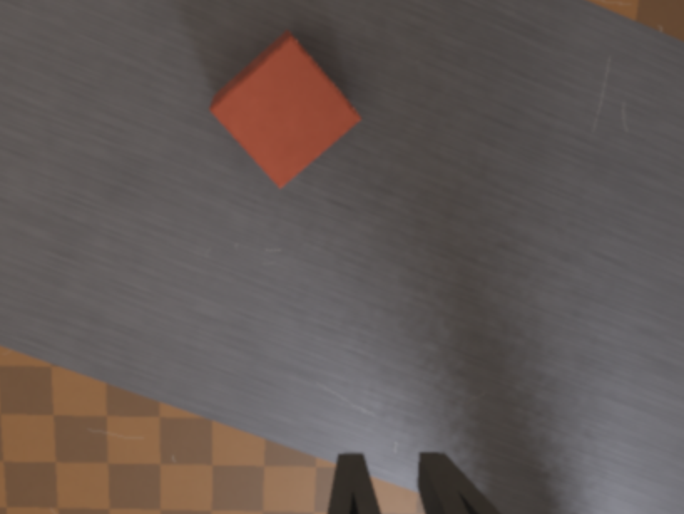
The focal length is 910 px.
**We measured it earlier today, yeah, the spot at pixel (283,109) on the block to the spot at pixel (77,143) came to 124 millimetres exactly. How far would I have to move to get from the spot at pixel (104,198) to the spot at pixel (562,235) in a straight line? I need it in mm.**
256

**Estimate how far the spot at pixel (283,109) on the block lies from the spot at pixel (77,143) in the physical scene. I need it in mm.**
124

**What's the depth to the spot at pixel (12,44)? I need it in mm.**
459

